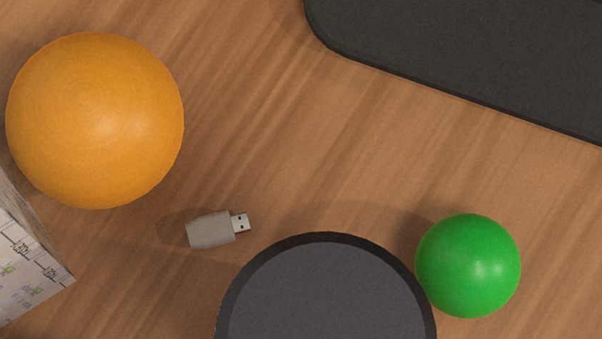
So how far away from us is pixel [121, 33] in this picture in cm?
around 51.1 centimetres
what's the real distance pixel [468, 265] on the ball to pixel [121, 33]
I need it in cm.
around 17.1 centimetres
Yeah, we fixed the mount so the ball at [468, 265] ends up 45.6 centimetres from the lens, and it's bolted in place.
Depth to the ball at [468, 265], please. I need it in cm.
45.6 centimetres
